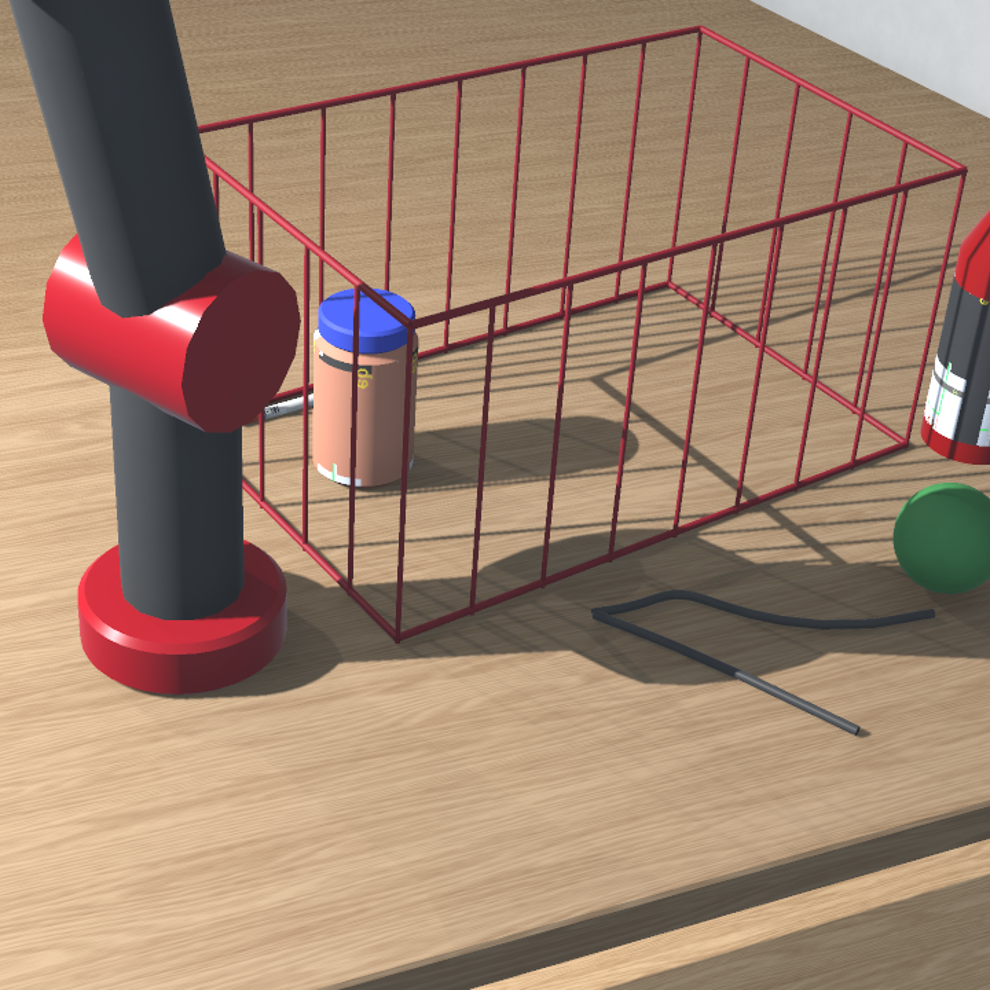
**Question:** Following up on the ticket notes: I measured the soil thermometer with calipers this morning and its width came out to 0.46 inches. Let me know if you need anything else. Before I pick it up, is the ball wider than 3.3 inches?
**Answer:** No

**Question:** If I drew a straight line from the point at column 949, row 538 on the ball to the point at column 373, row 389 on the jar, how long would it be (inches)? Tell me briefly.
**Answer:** About 13.8 inches apart.

